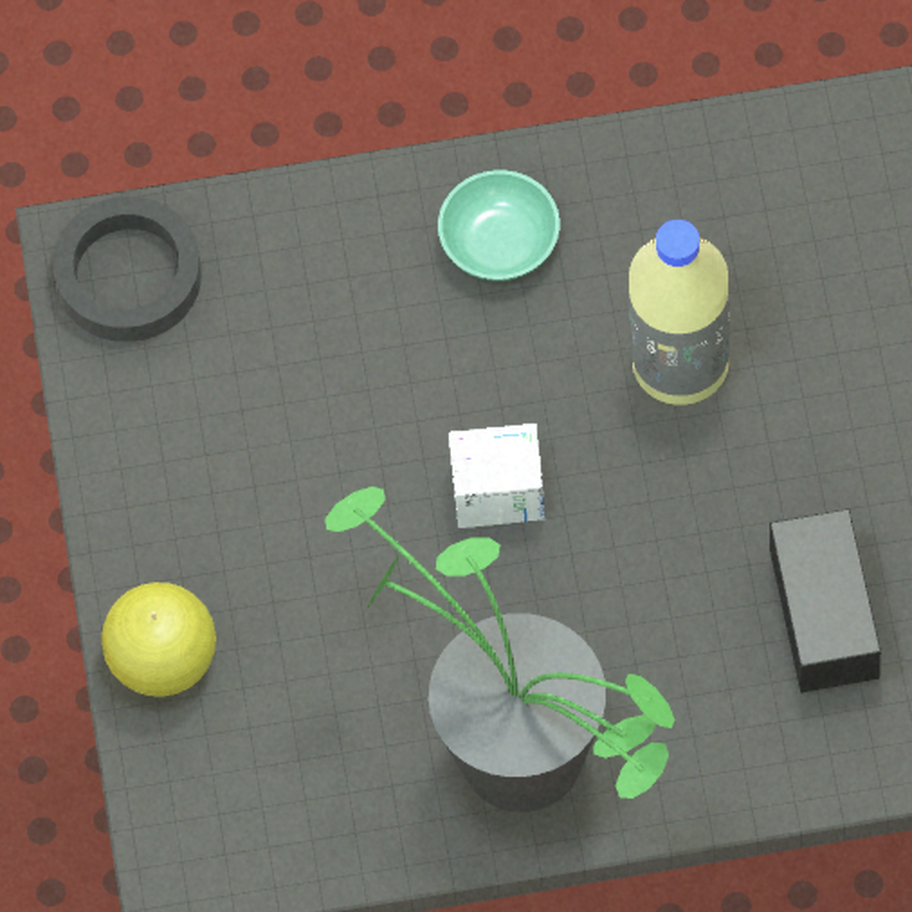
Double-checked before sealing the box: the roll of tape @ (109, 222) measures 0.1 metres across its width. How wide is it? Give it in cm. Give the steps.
True span ~ 10.0 cm (from the question)
No estimate is needed, so the answer is 10.0 cm.
